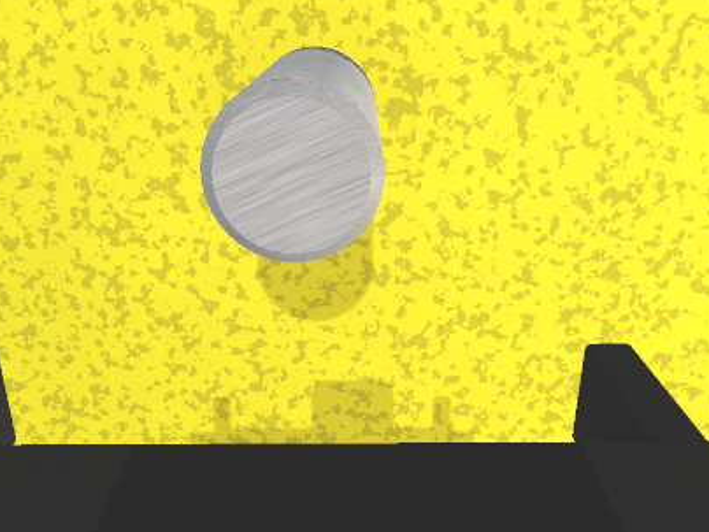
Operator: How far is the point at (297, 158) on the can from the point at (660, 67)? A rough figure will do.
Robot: around 8 inches
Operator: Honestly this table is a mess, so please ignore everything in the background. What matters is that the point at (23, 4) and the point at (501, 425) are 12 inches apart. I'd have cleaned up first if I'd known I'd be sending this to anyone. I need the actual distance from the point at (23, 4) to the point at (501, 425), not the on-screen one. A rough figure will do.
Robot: 12 inches
